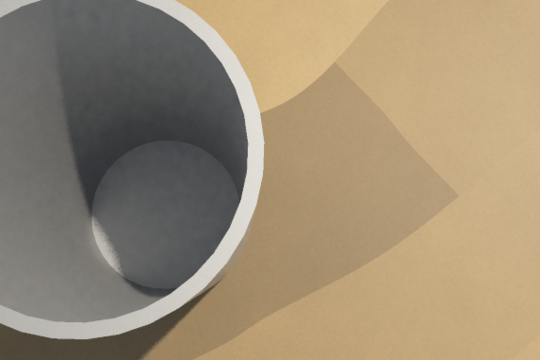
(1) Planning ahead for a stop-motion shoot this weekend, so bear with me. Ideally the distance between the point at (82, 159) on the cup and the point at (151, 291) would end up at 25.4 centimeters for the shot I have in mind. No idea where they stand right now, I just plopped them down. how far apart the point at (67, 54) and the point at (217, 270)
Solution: 6.7 centimeters
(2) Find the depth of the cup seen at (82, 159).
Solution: 29.9 centimeters
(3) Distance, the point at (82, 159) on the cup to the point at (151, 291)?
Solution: 4 centimeters
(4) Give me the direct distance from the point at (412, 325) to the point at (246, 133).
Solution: 12.1 centimeters
